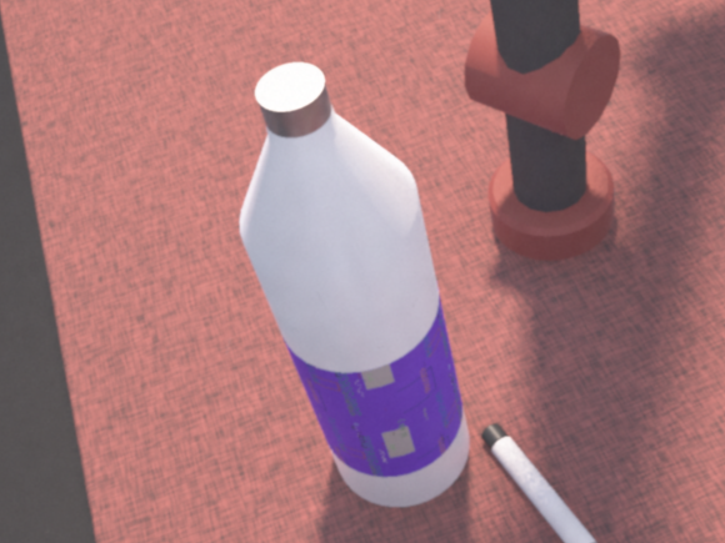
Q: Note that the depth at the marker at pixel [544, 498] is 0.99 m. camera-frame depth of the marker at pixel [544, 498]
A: The depth is 0.99 m.
